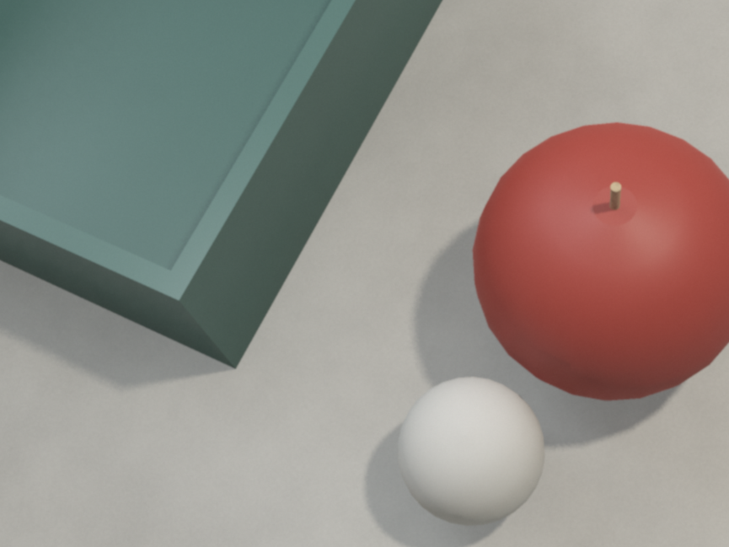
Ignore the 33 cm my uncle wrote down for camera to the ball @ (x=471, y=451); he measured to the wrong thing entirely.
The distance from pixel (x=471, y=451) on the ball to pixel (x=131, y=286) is 10.2 cm.
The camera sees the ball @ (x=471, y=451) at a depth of 30.9 cm.
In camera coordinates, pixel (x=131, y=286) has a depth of 33.4 cm.
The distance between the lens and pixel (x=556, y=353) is 30.5 cm.
